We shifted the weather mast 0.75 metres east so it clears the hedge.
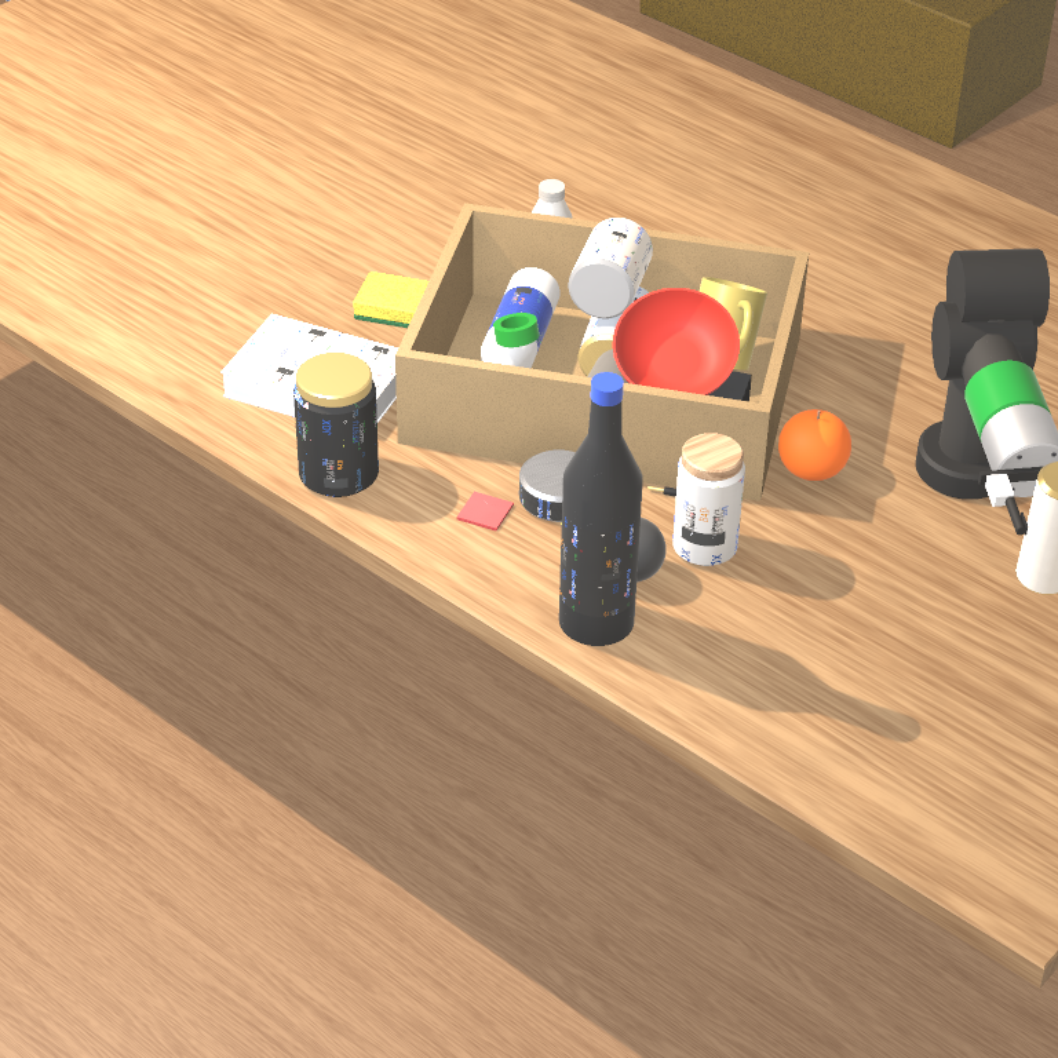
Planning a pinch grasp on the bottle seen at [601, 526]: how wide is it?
0.07 metres

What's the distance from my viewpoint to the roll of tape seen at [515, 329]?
2.56 metres

